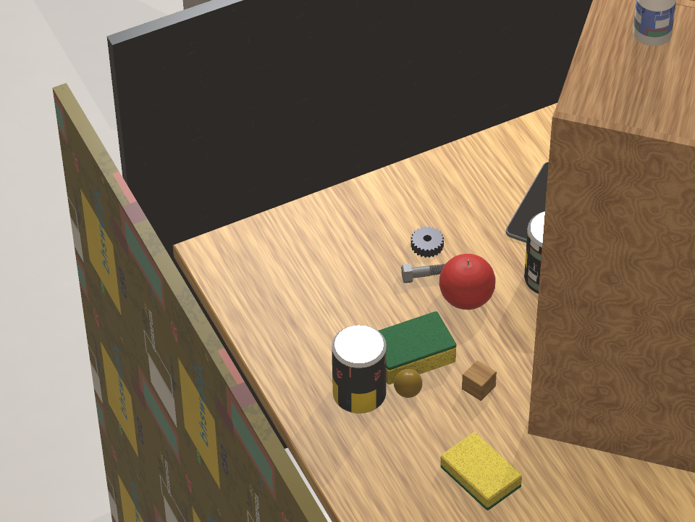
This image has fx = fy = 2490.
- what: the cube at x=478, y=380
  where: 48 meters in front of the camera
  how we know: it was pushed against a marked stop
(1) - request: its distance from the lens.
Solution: Roughly 3.43 meters. The 48 meters figure must have the wrong number or unit.
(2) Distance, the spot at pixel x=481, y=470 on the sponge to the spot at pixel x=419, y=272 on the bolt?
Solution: 0.37 meters
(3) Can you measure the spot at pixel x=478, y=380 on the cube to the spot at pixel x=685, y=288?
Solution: 0.43 meters
